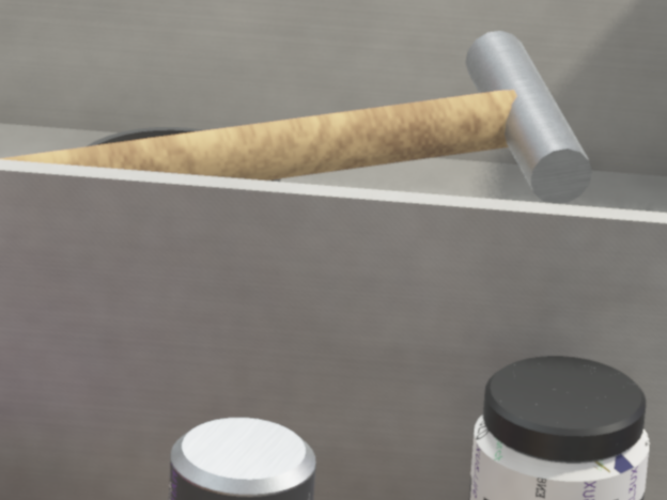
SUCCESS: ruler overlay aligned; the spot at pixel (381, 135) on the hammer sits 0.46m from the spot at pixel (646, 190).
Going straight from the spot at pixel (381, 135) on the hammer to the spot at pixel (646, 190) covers 0.46m.
